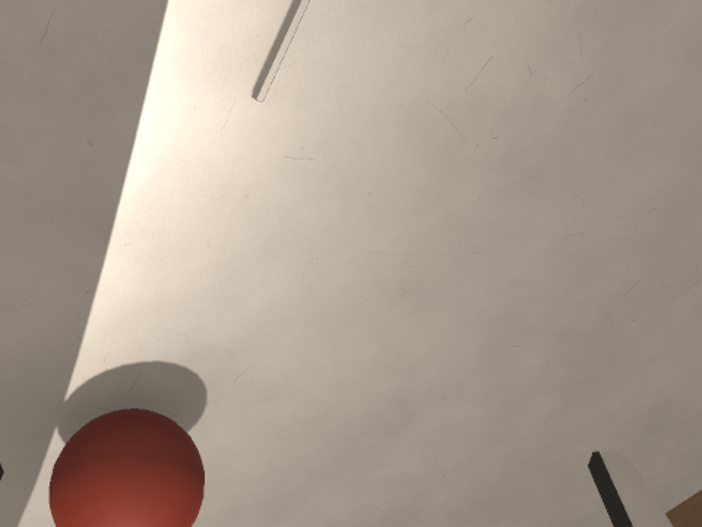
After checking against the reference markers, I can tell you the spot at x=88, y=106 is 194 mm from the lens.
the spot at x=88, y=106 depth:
194 mm
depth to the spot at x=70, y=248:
222 mm
